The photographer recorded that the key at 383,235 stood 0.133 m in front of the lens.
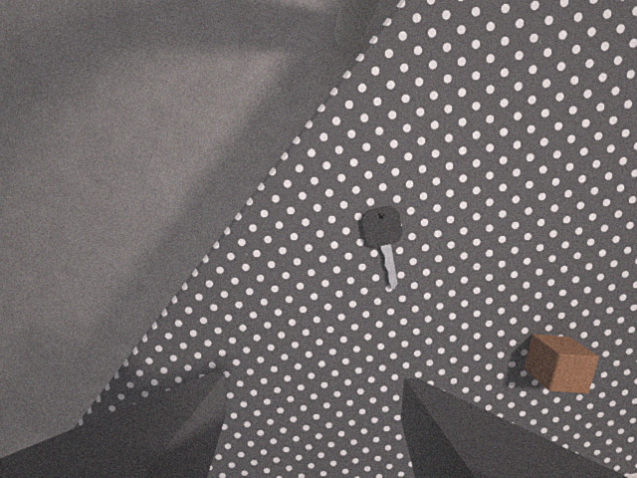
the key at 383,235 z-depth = 0.133 m
